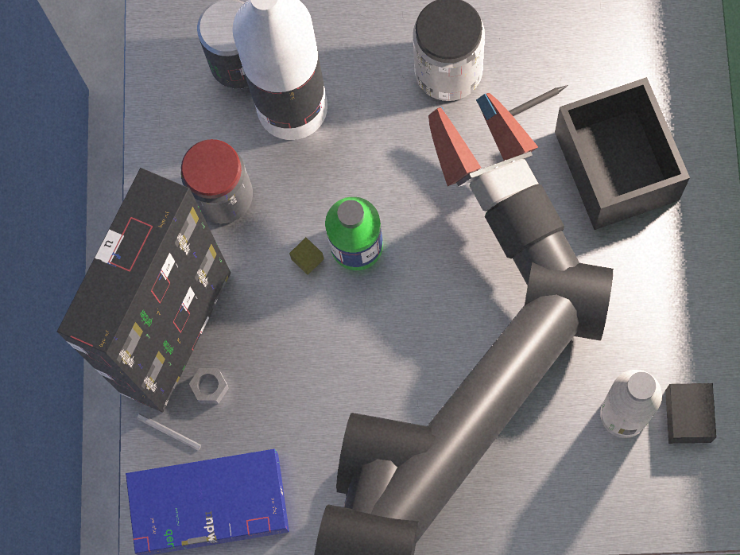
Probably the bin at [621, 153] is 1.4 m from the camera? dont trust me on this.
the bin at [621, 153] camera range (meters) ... 1.9
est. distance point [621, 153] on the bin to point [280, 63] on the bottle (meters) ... 0.46
